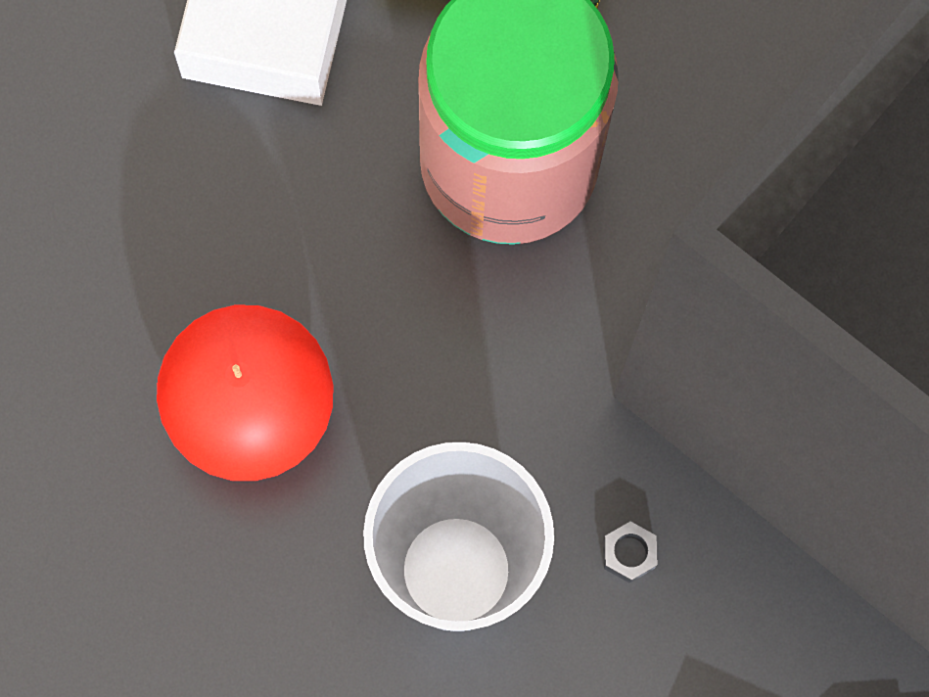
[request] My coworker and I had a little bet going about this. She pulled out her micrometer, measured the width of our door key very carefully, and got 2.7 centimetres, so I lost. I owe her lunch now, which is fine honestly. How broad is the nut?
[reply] My estimate is 2.2 centimetres.
